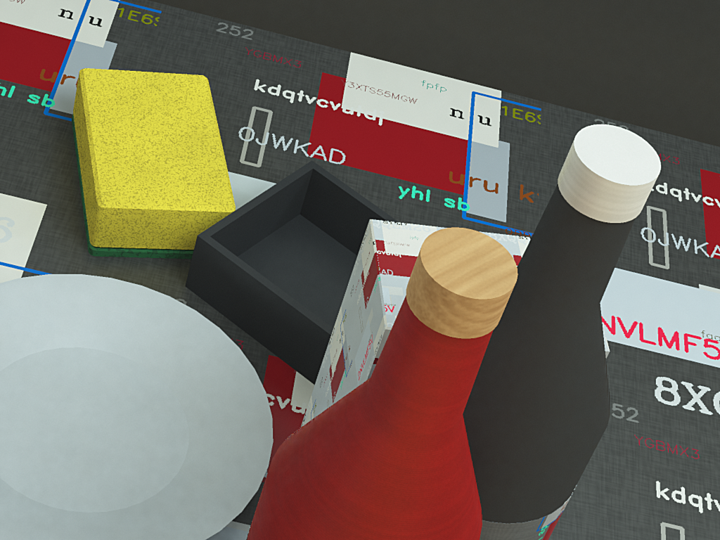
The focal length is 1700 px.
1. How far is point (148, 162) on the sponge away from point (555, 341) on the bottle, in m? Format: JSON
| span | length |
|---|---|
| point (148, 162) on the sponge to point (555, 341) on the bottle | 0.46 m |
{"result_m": 0.46}
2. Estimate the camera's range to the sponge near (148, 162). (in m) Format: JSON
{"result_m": 1.136}
